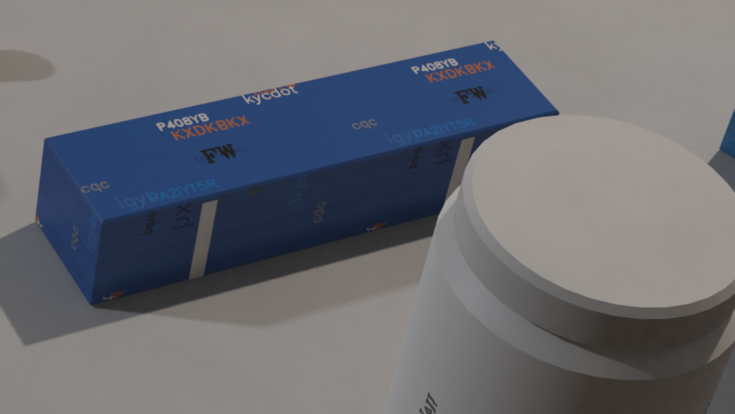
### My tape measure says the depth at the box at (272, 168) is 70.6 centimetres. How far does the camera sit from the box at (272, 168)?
70.6 centimetres

